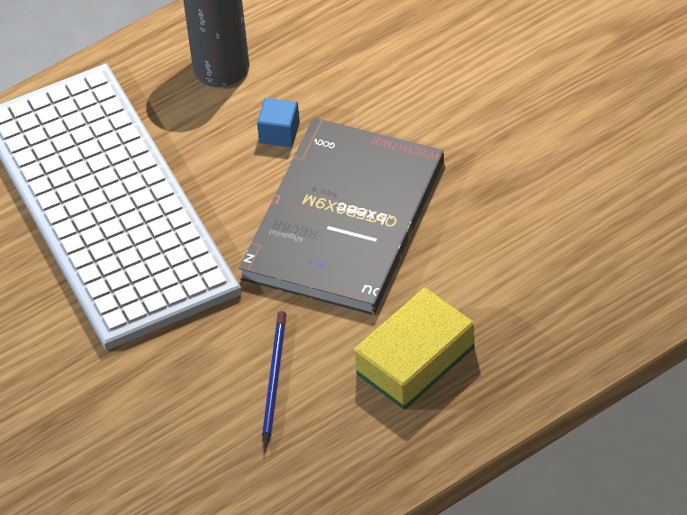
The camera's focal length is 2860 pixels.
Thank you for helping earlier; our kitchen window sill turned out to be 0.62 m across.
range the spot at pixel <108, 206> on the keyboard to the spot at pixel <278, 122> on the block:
0.17 m.
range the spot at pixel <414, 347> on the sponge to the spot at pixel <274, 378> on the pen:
0.13 m.
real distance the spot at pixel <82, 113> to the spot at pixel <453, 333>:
0.44 m.
